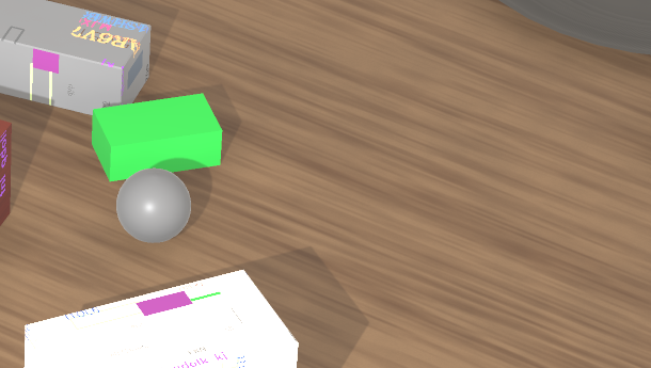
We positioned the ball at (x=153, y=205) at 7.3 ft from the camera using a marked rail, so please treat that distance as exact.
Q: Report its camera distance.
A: 7.3 ft
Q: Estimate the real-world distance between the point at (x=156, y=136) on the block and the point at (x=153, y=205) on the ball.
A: 0.3 ft
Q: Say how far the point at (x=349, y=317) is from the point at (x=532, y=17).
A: 1 ft
